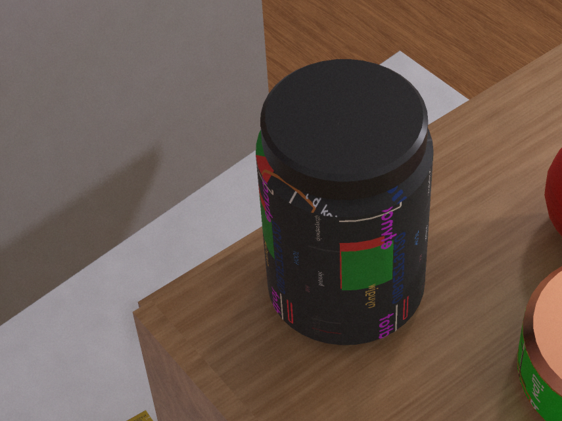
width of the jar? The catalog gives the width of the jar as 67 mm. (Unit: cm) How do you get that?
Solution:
Real size ≈ 6.7 cm (from the question)
Answer: 6.7 cm
